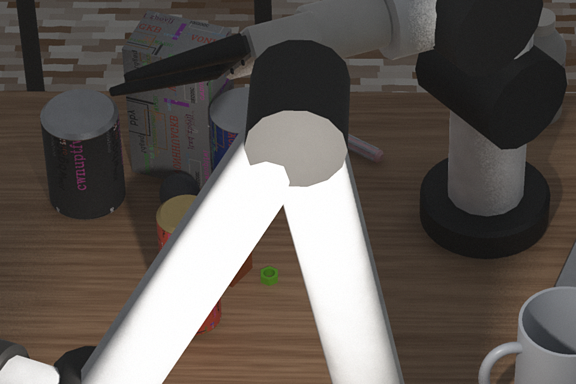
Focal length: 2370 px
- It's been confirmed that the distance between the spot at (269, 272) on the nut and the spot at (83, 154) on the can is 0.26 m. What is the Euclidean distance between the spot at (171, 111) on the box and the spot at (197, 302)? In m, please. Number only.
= 0.8
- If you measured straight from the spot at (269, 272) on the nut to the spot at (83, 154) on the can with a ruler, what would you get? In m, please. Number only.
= 0.26
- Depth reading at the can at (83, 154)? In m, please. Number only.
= 2.8
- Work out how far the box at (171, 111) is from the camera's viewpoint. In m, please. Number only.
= 2.85
